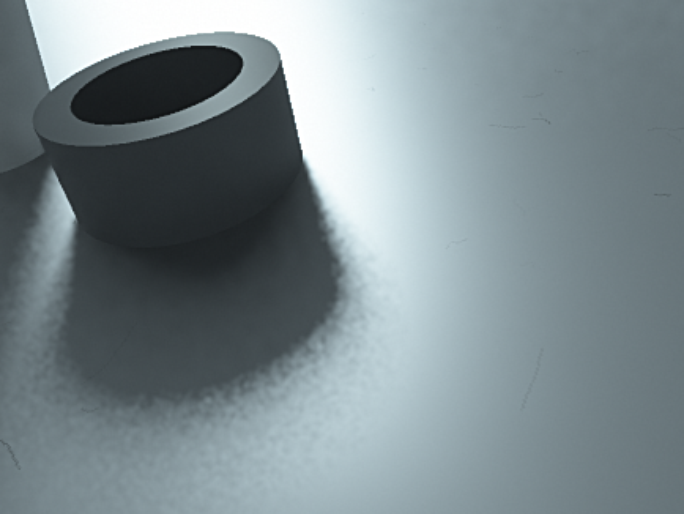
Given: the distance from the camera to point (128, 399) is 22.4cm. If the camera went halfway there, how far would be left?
11.2cm
